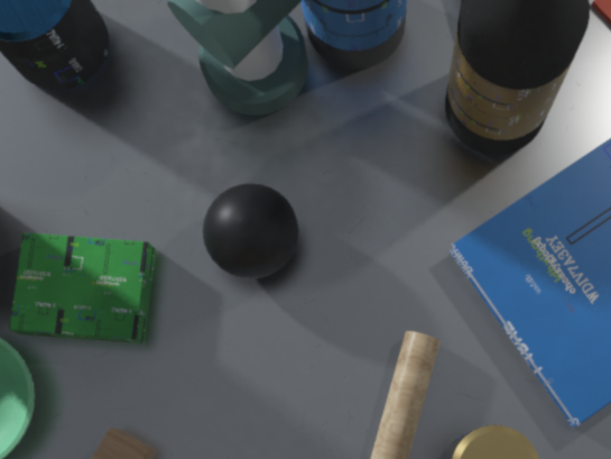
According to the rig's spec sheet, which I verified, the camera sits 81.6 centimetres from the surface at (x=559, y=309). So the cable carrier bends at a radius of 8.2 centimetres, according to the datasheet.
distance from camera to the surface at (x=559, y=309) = 81.6 centimetres.
